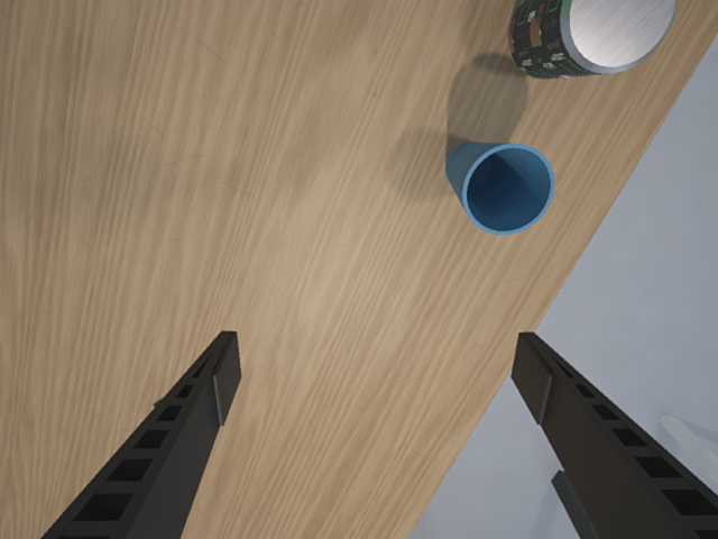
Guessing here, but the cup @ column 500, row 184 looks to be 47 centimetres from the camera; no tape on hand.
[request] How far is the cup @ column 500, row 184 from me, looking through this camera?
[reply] Close to 38.9 centimetres.
